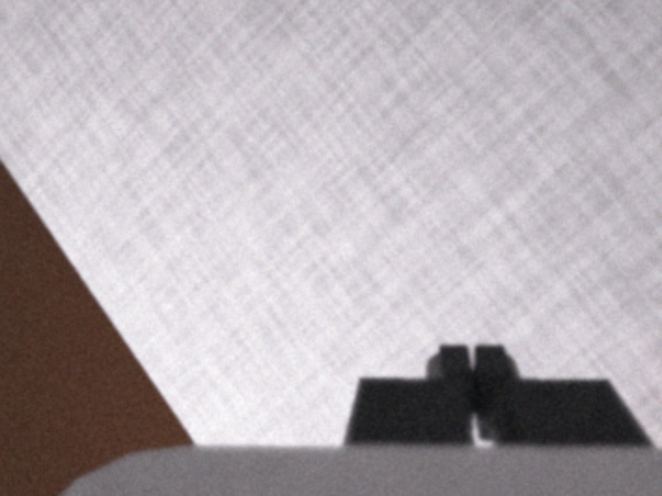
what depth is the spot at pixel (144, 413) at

I'd say 1284 mm.

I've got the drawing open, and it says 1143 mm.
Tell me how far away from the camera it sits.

It's 1143 mm away.

